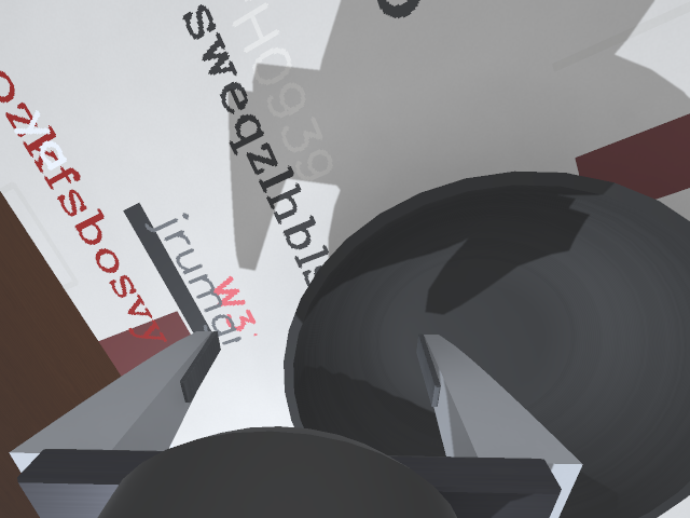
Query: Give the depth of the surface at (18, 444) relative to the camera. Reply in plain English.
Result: Somewhere near 1485 mm.
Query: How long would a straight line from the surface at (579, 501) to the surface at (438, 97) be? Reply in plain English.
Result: The distance is about 138 mm.
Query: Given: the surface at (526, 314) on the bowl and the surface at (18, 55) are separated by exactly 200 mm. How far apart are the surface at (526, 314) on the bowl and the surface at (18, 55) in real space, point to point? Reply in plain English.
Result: The stated value is 200 mm.
